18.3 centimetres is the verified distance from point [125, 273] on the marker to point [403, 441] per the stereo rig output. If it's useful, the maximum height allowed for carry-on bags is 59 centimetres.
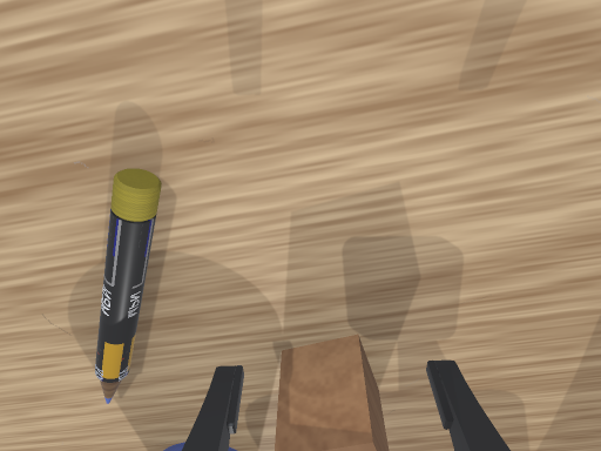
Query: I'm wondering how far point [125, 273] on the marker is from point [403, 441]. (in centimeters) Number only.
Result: 18.3
